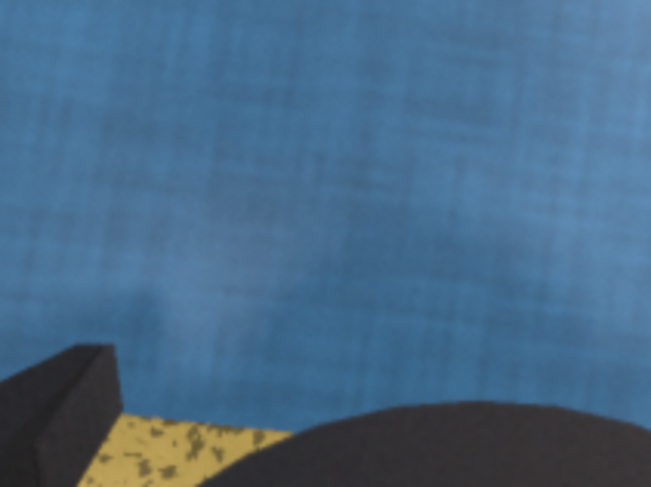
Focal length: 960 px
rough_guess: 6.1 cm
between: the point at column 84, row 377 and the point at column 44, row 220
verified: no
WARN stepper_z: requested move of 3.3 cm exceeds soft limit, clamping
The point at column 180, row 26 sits 16.5 cm from the camera.
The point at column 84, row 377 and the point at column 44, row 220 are 4.9 cm apart.
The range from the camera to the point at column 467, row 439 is 6.2 cm.
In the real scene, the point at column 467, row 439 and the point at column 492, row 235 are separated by 10.4 cm, point to point.
